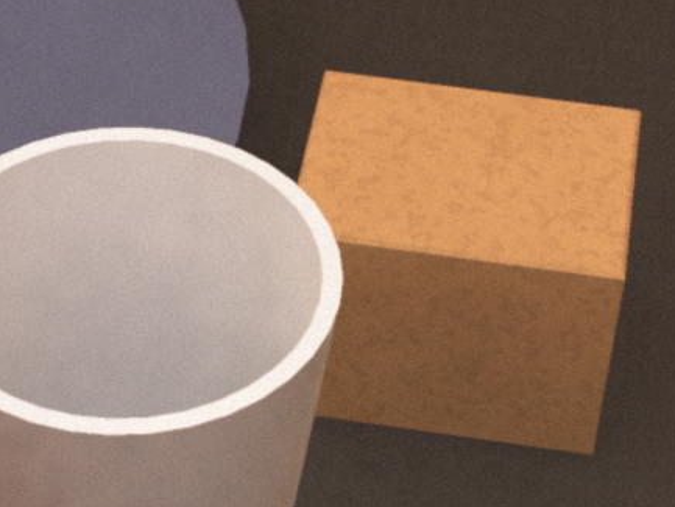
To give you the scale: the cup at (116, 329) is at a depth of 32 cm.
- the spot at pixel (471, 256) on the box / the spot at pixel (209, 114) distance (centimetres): 7
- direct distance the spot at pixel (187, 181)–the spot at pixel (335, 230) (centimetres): 4
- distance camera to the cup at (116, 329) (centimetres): 32
